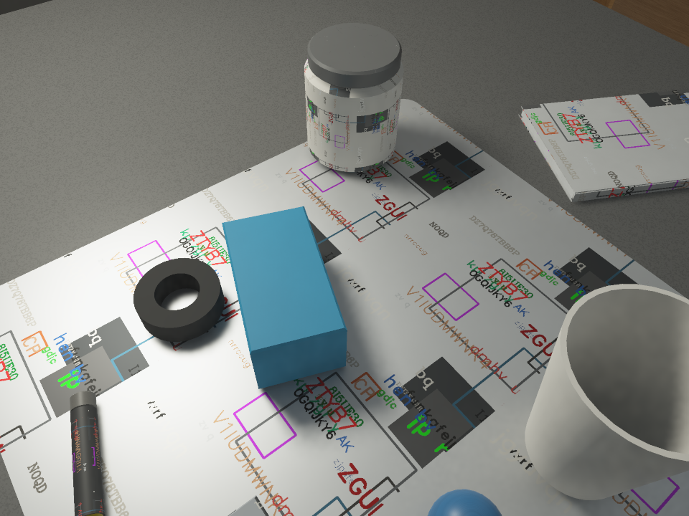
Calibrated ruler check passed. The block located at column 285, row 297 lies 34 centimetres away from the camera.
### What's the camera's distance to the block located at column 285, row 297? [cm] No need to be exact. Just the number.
34

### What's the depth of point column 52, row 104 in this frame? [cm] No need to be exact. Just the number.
54

